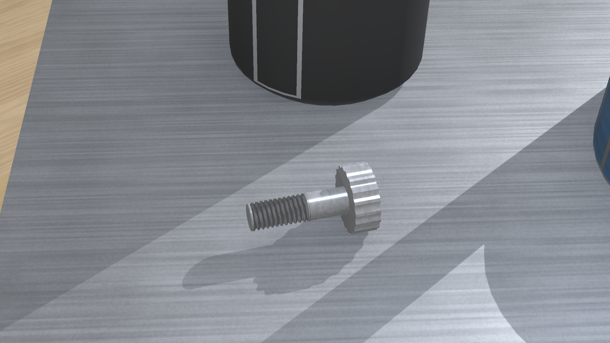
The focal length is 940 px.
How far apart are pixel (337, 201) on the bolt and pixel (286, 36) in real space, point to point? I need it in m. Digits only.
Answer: 0.058
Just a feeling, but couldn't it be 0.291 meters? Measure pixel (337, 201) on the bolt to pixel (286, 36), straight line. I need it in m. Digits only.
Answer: 0.058
